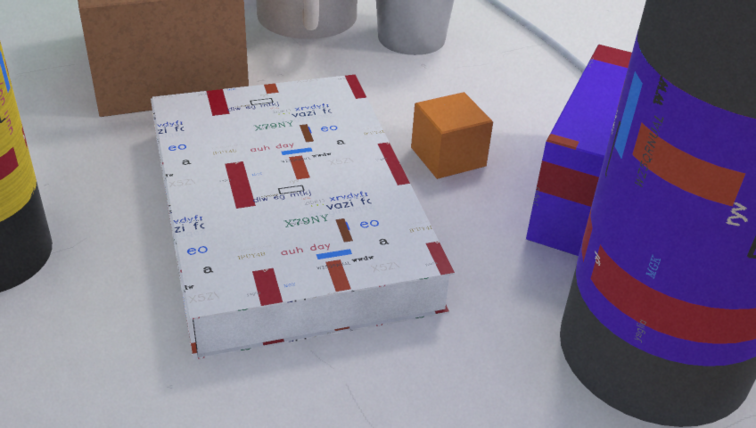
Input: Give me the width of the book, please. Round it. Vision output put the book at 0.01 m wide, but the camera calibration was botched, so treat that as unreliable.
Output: 0.12 m.
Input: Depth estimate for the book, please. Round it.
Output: 0.43 m.
